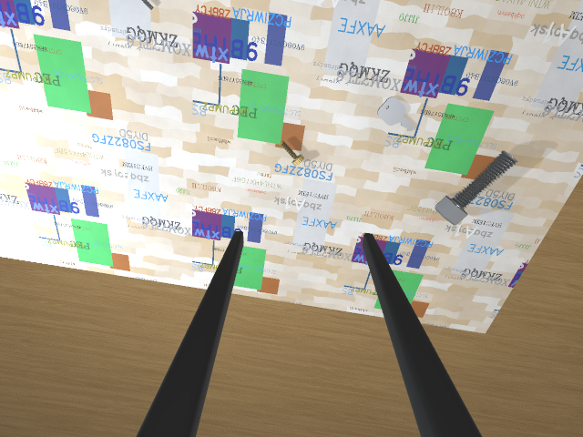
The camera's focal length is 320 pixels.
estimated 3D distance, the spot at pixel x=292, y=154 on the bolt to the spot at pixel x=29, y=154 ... 12.8 in
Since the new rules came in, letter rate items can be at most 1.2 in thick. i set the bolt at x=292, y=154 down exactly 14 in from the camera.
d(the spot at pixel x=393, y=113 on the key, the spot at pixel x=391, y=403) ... 67.4 in
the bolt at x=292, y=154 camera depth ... 14 in
